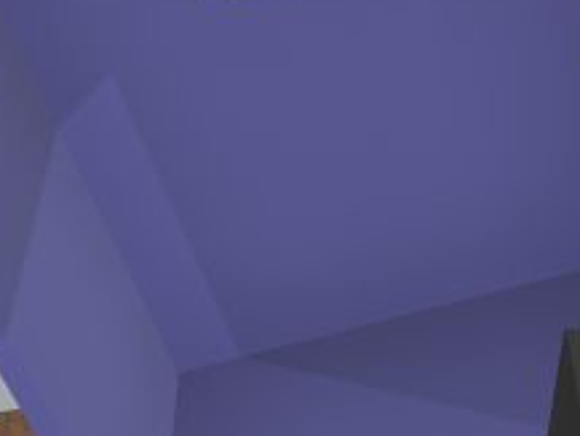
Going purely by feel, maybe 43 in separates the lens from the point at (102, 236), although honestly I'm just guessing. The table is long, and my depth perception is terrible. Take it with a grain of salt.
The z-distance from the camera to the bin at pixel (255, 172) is 13.8 in.
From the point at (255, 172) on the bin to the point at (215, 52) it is 1.3 in.
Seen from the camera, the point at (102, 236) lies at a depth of 14 in.
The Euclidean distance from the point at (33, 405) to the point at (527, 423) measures 4.4 in.
